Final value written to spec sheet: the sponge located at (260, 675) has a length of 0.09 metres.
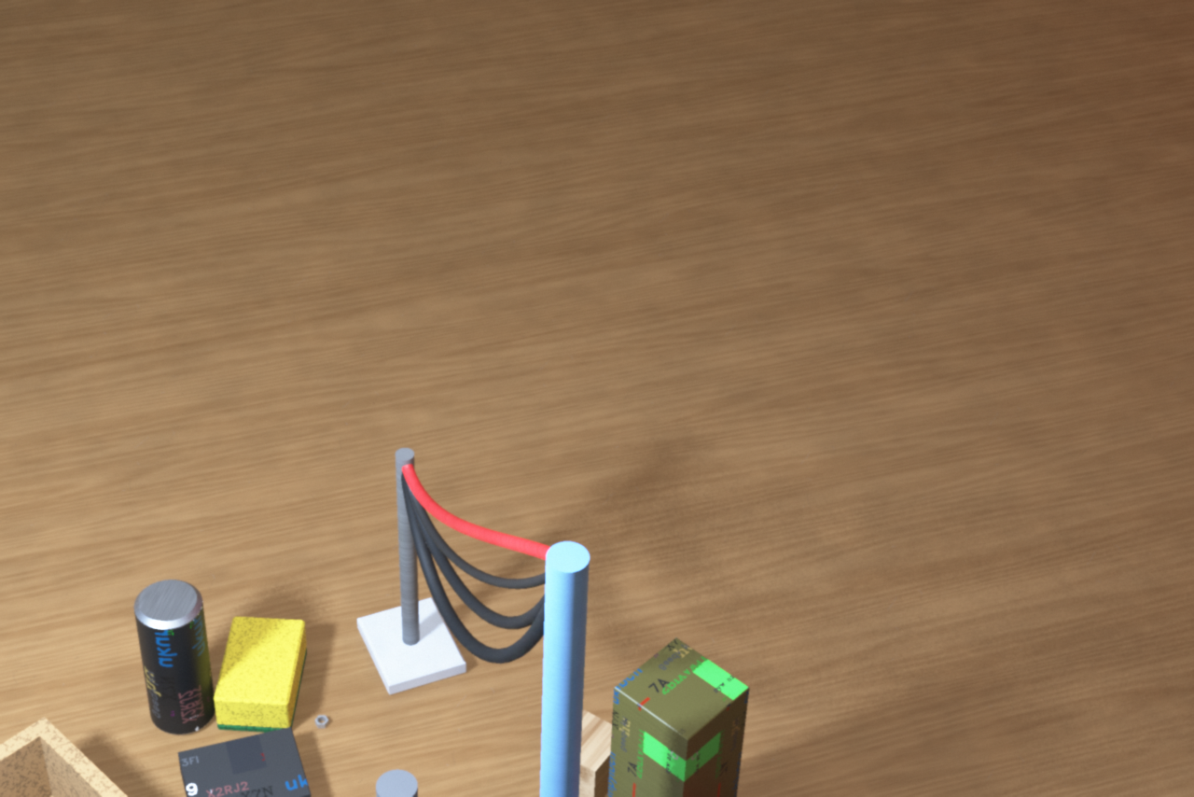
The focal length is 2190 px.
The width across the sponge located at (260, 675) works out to 0.06 metres.
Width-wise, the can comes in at 0.05 metres.
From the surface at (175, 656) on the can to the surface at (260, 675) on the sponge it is 0.08 metres.
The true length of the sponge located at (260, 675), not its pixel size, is 0.09 metres.
